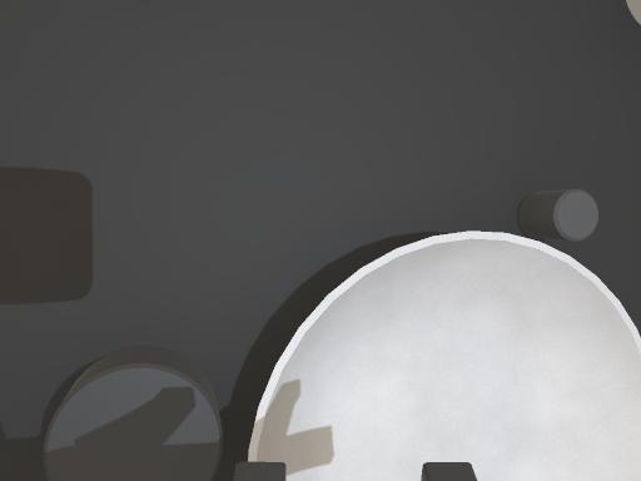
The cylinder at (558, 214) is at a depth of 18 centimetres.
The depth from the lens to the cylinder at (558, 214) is 18 centimetres.
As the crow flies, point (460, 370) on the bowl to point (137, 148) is 13 centimetres.
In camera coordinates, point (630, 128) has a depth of 21 centimetres.
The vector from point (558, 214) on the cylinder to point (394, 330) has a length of 7 centimetres.
